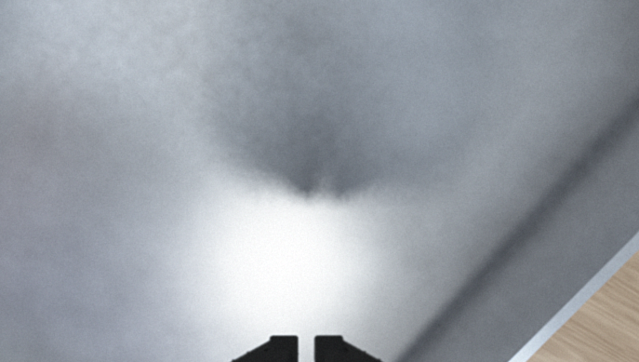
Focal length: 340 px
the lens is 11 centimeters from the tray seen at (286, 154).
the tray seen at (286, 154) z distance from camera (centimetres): 11
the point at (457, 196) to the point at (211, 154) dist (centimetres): 8
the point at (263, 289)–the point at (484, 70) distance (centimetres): 10
